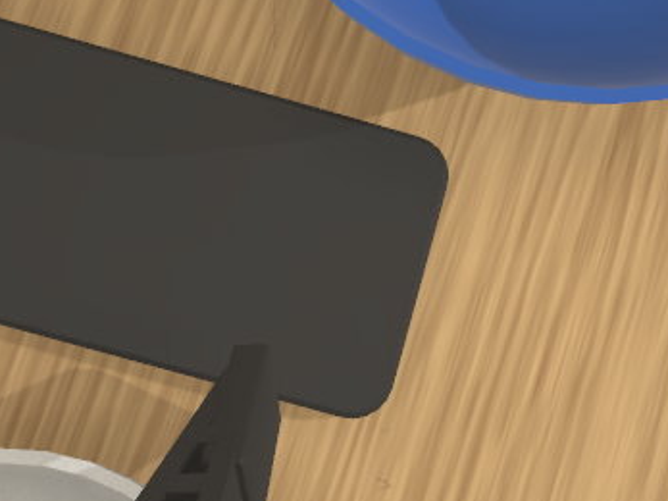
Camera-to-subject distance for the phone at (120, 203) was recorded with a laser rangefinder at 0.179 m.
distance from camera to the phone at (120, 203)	0.179 m.
